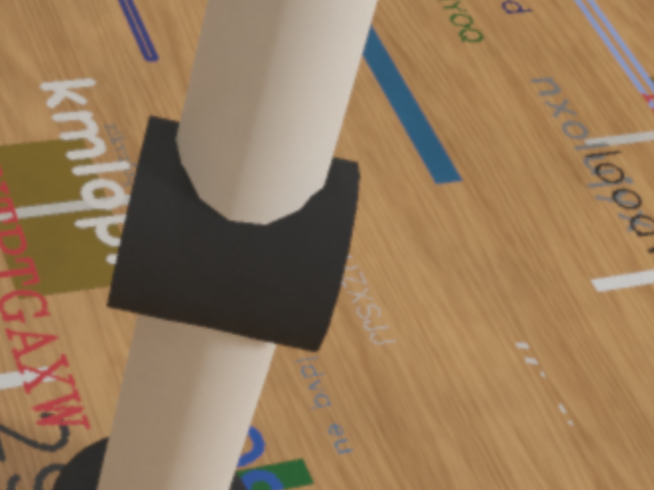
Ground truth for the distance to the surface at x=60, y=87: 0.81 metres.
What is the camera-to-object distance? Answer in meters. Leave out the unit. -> 0.81
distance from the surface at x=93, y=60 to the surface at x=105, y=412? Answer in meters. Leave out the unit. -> 0.222
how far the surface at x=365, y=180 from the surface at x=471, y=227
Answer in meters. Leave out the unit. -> 0.057
